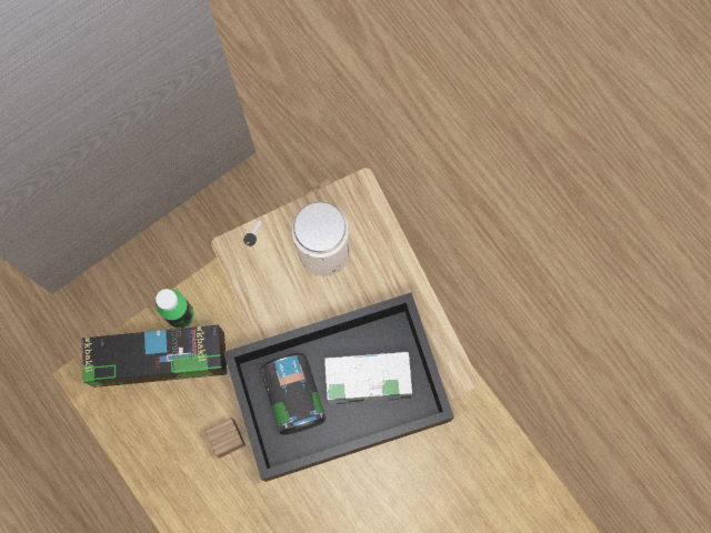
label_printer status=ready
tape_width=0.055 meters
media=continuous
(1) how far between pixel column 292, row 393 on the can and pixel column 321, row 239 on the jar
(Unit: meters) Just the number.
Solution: 0.24
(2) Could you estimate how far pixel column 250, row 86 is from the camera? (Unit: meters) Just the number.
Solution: 2.56
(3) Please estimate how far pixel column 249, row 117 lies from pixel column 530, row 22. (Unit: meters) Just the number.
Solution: 0.7
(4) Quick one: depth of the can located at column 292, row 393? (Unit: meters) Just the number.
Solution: 1.63
